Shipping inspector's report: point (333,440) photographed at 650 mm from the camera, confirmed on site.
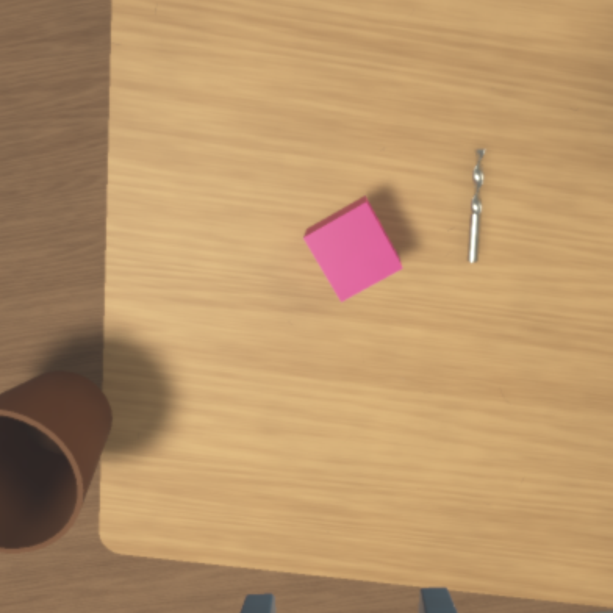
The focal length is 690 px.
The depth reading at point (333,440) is 650 mm.
